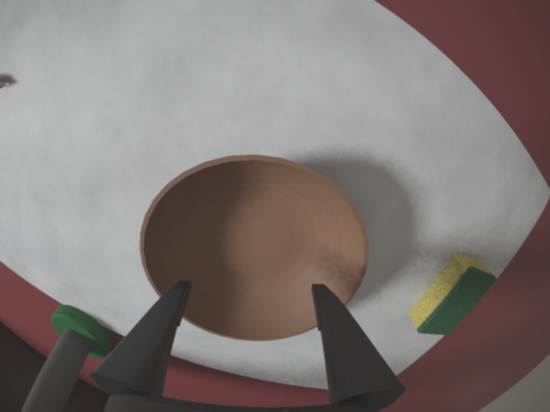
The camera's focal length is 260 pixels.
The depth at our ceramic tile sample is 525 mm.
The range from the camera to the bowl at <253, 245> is 195 mm.
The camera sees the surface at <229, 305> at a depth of 204 mm.
